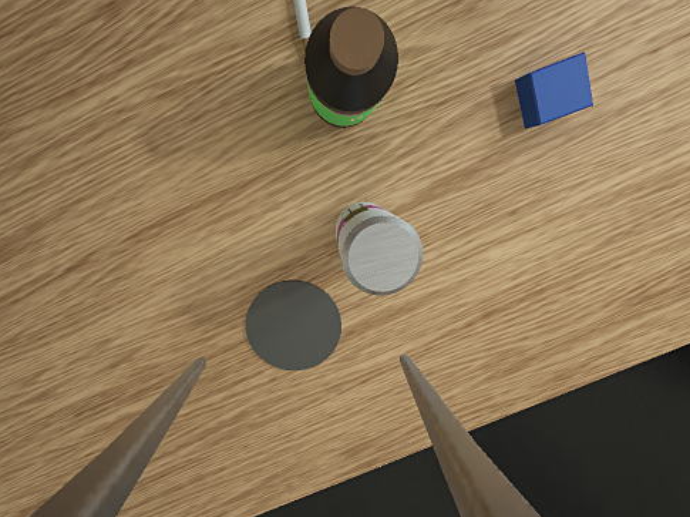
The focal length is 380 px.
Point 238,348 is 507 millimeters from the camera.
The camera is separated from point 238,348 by 507 millimeters.
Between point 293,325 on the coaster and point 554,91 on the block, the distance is 398 millimeters.
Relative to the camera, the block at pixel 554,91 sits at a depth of 431 millimeters.
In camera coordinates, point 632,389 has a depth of 1601 millimeters.
